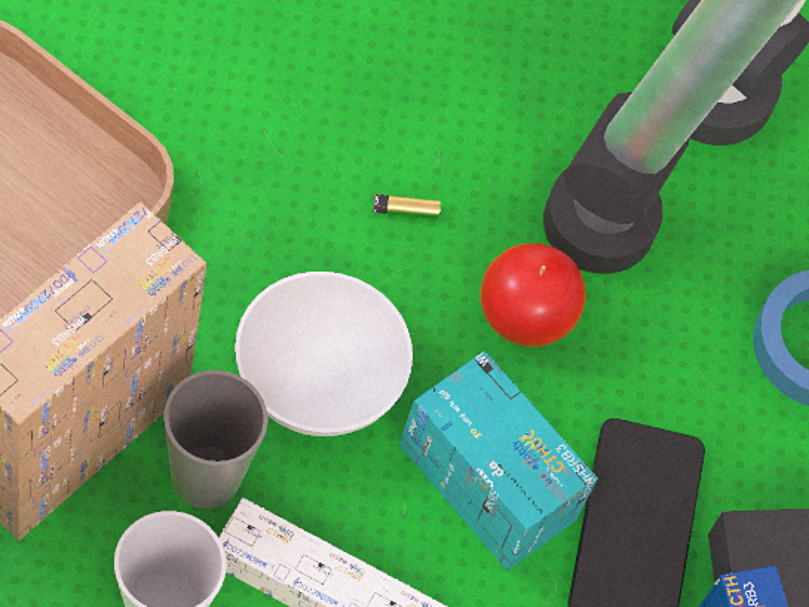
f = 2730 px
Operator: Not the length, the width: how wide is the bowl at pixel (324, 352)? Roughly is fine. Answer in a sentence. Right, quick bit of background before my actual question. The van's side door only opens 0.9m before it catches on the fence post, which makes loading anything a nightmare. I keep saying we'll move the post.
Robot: It measures about 0.1m.
